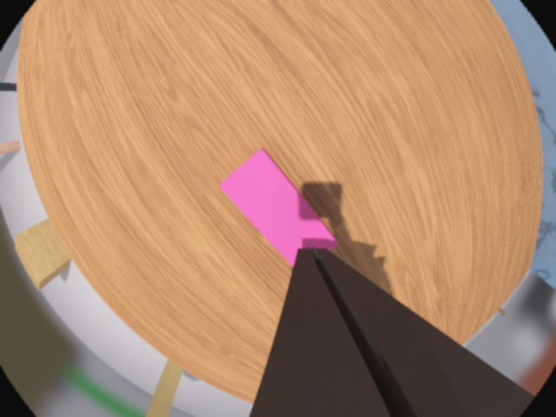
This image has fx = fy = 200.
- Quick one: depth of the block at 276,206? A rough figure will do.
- 6 in
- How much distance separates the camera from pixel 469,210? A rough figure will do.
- 7 in
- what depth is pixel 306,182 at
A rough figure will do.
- 7 in
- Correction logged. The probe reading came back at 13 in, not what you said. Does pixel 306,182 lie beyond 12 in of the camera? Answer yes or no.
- yes
